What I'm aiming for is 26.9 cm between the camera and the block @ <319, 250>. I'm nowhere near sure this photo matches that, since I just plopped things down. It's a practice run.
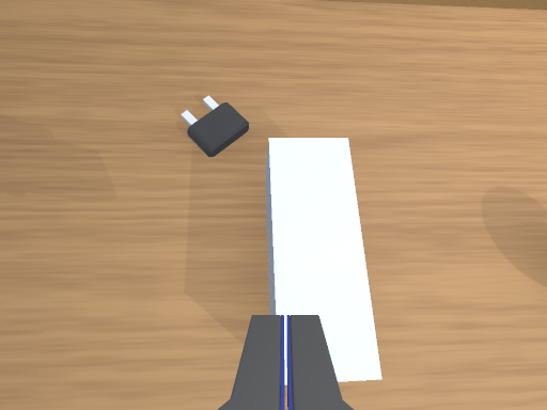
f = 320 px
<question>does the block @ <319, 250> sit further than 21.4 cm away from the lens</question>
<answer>No</answer>
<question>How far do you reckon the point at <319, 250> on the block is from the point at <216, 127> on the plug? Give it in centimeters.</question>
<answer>13.1 cm</answer>
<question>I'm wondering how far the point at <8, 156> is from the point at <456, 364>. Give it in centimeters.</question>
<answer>35.4 cm</answer>
